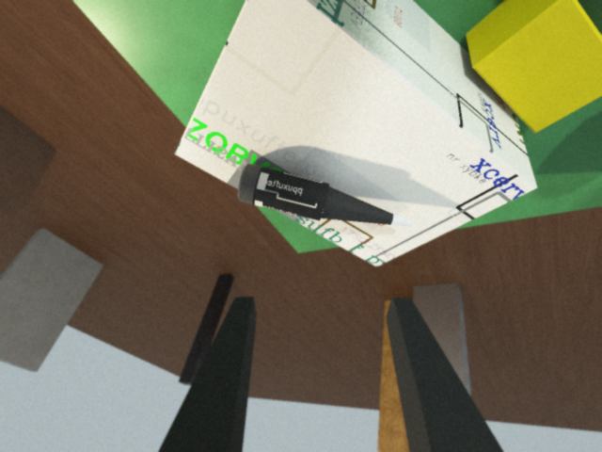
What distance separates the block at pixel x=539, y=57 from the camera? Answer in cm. 14.8 cm
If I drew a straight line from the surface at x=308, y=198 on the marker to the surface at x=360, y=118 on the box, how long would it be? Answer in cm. 4.2 cm
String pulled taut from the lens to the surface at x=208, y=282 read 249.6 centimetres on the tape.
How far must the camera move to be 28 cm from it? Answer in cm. 221.6 cm
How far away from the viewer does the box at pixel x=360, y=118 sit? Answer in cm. 15.1 cm
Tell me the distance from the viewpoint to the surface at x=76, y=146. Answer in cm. 160.4 cm
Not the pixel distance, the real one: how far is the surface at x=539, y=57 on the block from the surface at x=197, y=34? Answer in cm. 19.3 cm
